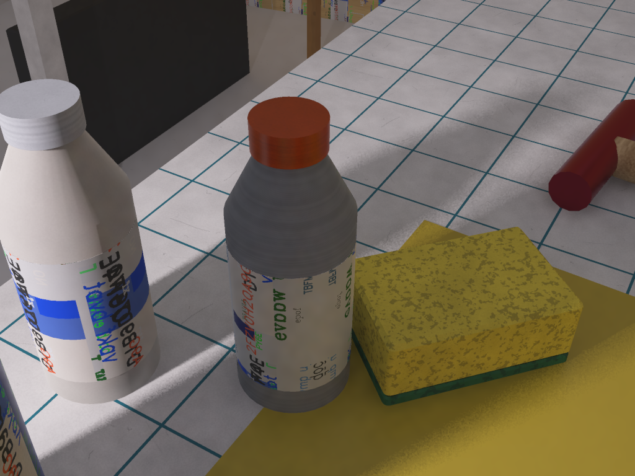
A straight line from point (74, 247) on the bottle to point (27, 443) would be 8 cm long.
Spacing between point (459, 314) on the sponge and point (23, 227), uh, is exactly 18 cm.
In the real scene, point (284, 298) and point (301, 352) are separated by 3 cm, point to point.
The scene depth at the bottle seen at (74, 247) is 28 cm.
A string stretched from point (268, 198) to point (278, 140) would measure 2 cm.
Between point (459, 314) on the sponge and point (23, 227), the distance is 18 cm.
